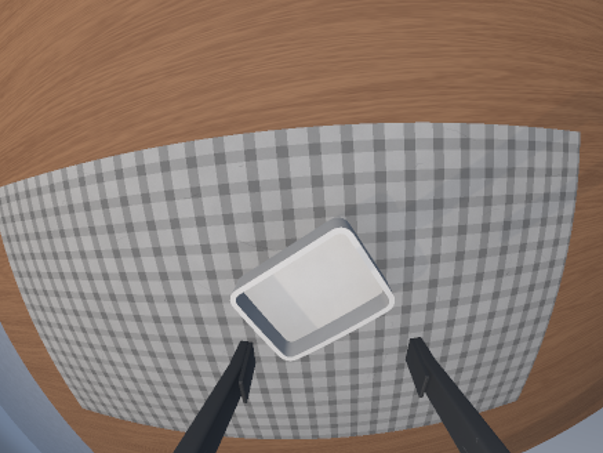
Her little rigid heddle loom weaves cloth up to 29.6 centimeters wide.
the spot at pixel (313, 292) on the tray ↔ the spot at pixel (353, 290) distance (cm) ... 2.8
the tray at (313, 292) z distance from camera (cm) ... 20.6
